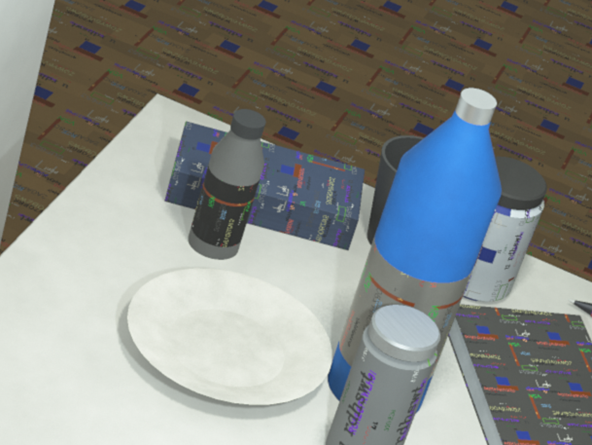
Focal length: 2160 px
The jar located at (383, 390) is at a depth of 1.76 m.
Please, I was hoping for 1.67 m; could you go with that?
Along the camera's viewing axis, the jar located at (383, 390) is 1.76 m out.
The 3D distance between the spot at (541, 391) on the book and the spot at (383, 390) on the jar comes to 0.23 m.
